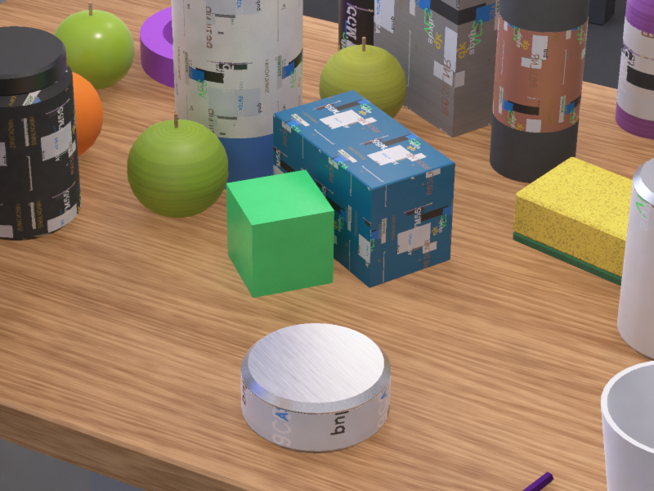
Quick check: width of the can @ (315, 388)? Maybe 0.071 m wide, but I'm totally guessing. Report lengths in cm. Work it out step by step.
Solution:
Distance from the camera: about 107.7 cm
Edge pixels: (241, 388), (390, 388)
Size in the image = 390 - 241 = 149 px
Focal length: about 1930 px
Physical size = distance from the camera * size in the image / focal length = 107.7 * 149 / 1930 = 8.3 cm
